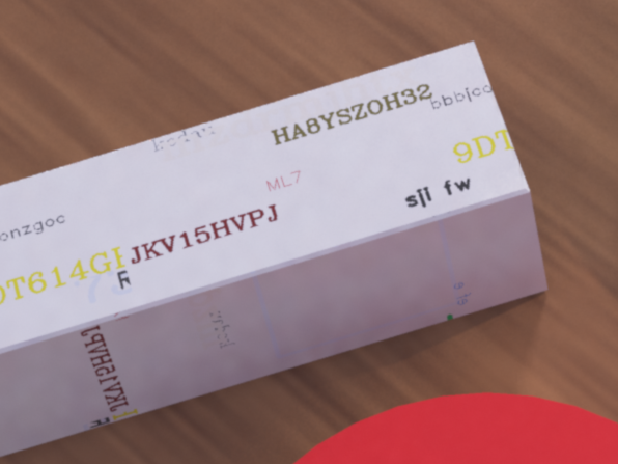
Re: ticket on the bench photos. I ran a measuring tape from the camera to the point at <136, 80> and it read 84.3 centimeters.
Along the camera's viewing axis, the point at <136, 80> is 84.3 centimeters out.
